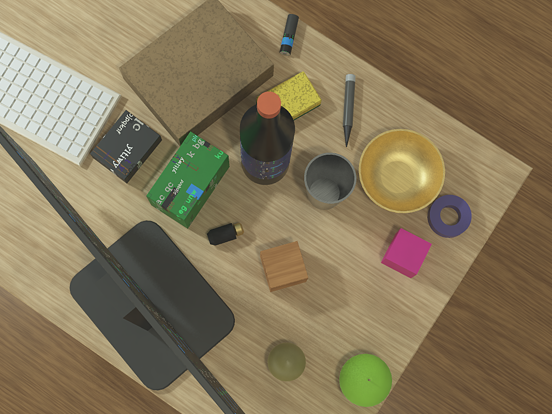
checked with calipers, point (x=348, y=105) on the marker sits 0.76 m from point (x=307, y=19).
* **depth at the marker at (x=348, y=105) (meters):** 1.13
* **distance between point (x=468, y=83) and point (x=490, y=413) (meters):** 0.65
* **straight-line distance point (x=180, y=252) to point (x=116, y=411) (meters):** 0.7
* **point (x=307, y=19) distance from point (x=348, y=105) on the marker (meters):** 0.76
